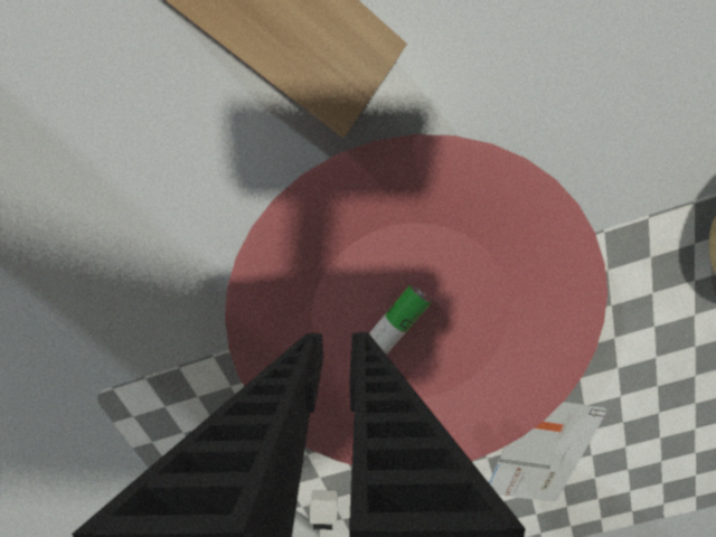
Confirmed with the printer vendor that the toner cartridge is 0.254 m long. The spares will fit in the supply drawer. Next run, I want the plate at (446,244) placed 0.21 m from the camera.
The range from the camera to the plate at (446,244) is 0.181 m.
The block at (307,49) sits 0.125 m from the camera.
